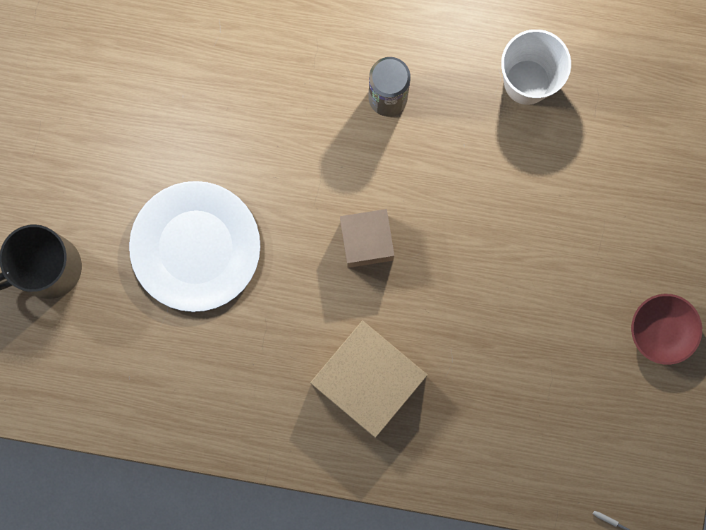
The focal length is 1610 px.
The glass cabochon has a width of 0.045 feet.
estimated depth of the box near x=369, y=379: 7 feet
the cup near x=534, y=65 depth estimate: 7 feet
